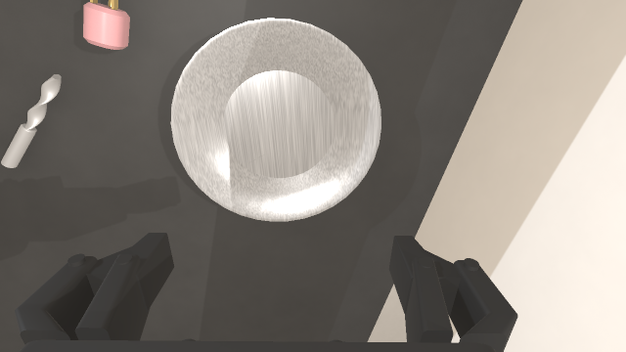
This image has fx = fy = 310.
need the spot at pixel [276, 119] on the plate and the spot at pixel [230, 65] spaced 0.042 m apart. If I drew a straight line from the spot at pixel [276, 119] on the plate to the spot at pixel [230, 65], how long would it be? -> ~0.057 m.
